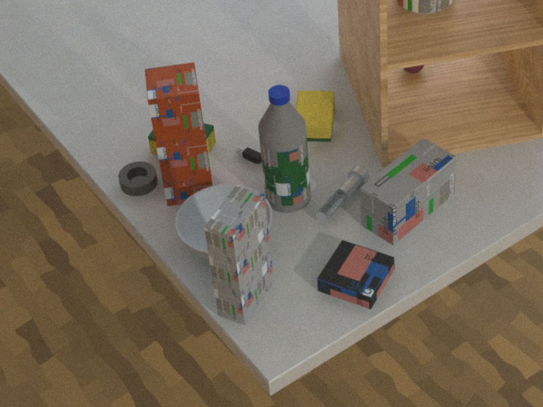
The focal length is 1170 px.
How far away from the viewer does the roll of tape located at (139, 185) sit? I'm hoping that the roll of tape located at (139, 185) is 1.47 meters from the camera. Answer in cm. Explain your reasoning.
True span ≈ 5.6 cm
Endpoints: (119, 182), (155, 175)
Span in pixels = √((155 - 119)² + (182 - 175)²) = 37 px
Depth = focal length · true span / span in pixels = 1170 · 5.6 / 37 = 177.1 cm
